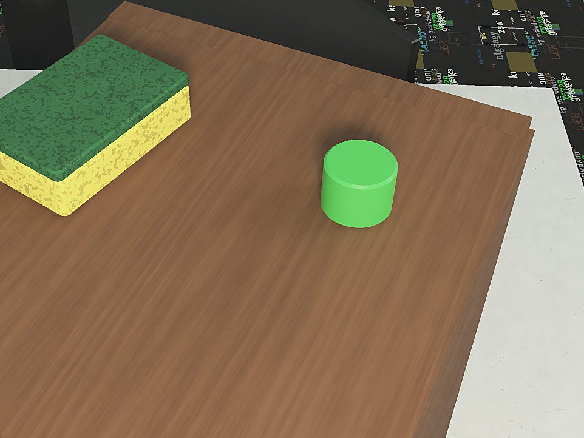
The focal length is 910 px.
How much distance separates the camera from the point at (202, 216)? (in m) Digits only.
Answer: 0.397
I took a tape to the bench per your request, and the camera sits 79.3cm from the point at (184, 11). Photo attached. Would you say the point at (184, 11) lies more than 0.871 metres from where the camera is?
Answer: nope
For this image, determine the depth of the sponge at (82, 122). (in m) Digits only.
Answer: 0.397
